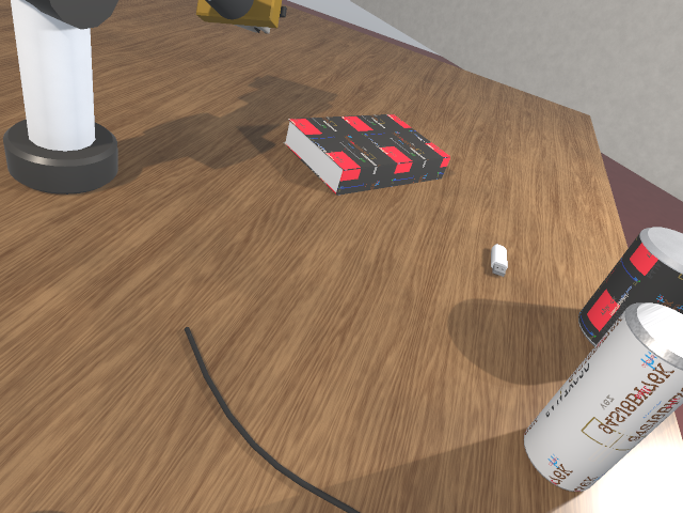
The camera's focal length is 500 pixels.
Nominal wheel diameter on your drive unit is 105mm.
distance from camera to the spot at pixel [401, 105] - 855mm
